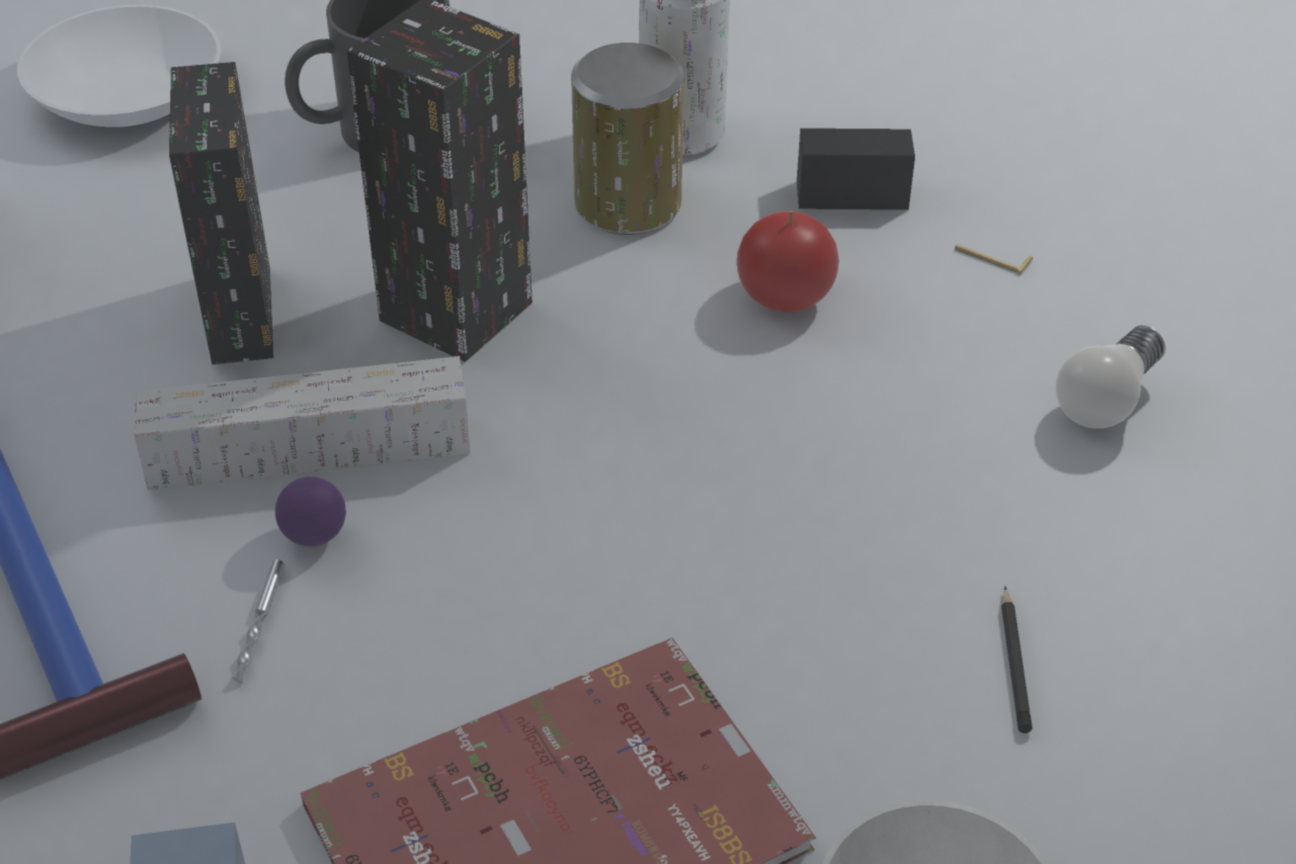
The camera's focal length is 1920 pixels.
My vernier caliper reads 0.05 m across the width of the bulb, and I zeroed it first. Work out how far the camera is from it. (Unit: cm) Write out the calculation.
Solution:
Physical span = 5.0 cm (given)
Opposite edges: (1100, 346), (1129, 414)
Apparent span = √((1129 - 1100)² + (414 - 346)²) = 74 px
Distance = focal length × physical span / apparent span = 1920 × 5.0 / 74 = 129.7 cm
